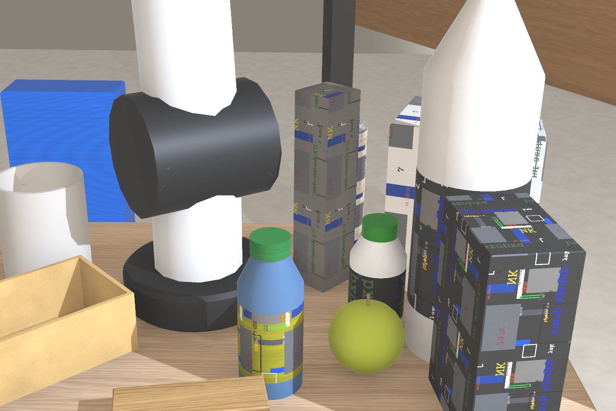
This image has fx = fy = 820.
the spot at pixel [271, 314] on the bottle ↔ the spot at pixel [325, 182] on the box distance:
17 centimetres.
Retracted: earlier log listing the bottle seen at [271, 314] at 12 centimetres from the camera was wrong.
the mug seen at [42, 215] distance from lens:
70 centimetres.
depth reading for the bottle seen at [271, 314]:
59 centimetres.
